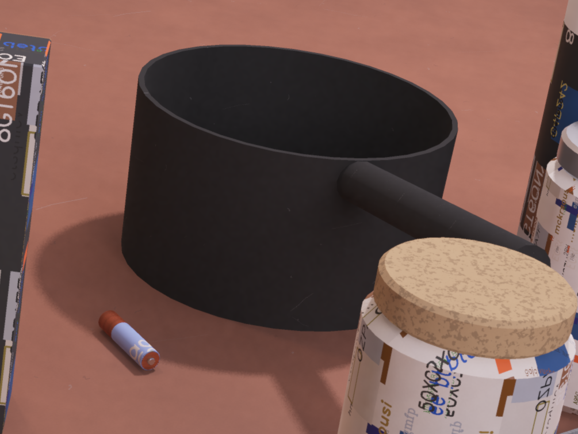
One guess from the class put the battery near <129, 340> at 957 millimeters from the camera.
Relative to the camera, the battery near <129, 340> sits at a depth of 900 millimeters.
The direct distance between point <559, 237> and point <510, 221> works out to 247 millimeters.
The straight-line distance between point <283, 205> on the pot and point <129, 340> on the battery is 102 millimeters.
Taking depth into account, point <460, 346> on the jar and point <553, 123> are 354 millimeters apart.
